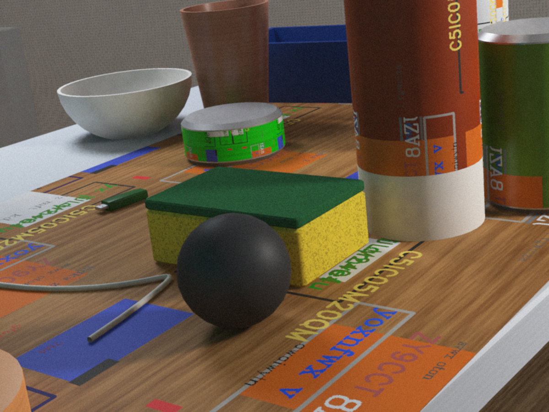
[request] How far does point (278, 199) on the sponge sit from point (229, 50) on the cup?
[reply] 34.1cm
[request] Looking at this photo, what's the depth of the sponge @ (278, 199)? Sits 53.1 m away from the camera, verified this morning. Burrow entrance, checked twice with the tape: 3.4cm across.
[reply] Roughly 53.1cm. The 53.1 m figure must have the wrong number or unit.
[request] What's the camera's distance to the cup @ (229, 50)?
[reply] The camera is 84.1cm from the cup @ (229, 50).
